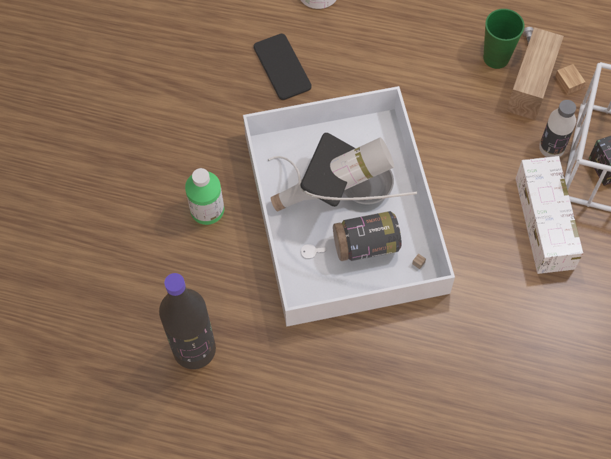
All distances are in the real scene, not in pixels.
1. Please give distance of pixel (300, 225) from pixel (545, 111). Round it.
0.5m.
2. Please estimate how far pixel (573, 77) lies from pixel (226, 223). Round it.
0.7m.
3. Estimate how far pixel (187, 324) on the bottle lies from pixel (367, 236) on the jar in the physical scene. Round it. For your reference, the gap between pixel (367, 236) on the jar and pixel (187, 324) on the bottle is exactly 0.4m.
0.4m.
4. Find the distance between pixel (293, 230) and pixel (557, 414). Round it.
0.6m.
